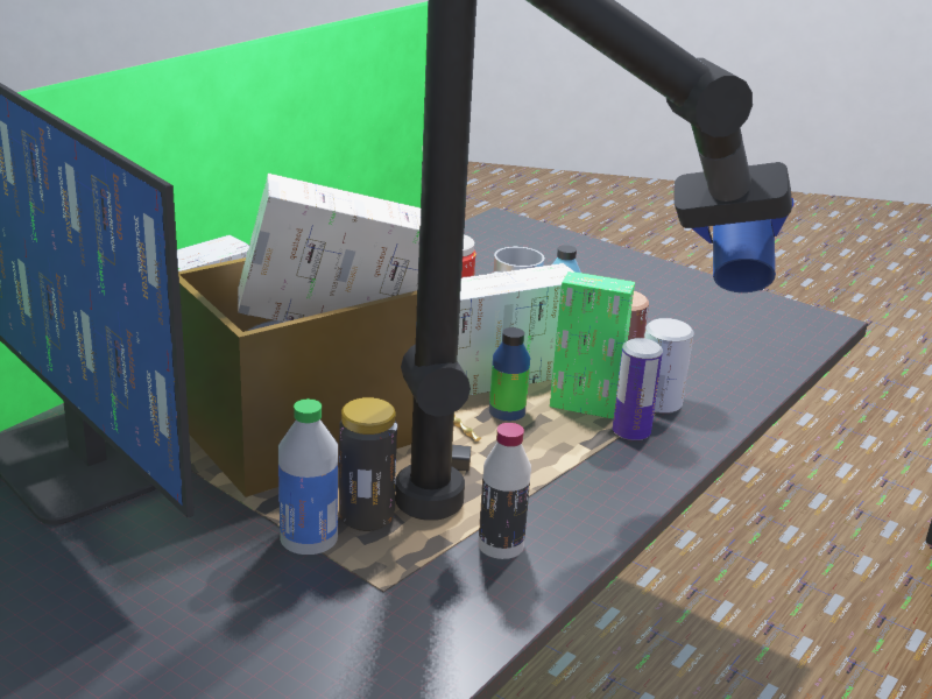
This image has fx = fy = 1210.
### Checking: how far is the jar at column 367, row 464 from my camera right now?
1.37 m

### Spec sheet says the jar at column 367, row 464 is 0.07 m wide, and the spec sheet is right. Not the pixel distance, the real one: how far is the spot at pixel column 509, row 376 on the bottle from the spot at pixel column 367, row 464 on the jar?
0.35 m

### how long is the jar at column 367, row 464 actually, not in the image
0.17 m

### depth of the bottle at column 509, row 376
1.78 m

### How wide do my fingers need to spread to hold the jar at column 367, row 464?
0.07 m

